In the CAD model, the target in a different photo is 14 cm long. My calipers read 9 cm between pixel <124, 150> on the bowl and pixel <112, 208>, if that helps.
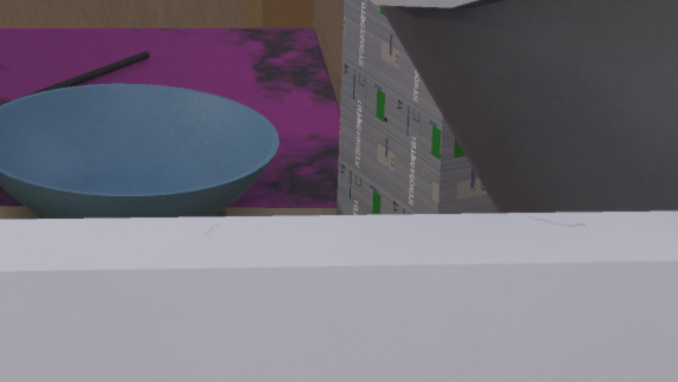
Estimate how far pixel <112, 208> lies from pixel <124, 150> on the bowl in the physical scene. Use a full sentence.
The 3D distance between pixel <124, 150> on the bowl and pixel <112, 208> comes to 9 cm.
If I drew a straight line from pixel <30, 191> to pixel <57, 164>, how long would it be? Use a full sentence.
As the crow flies, pixel <30, 191> to pixel <57, 164> is 7 cm.
